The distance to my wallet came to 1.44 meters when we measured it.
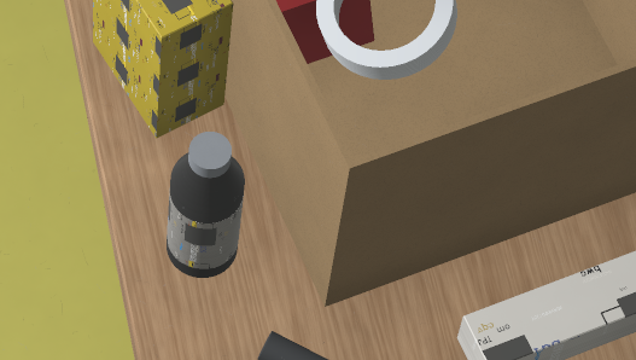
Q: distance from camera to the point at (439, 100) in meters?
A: approx. 2.23 meters
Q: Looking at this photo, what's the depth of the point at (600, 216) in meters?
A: approx. 2.2 meters
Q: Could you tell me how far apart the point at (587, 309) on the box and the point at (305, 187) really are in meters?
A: approx. 0.23 meters
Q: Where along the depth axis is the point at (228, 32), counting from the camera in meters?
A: approx. 2.12 meters
